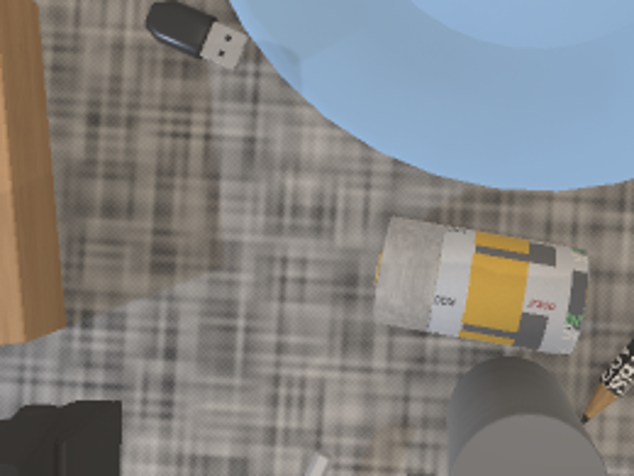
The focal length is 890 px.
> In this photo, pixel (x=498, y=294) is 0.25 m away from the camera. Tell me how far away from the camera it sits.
0.25 m.
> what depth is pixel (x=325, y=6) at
Roughly 0.272 m.
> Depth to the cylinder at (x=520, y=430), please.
Roughly 0.213 m.
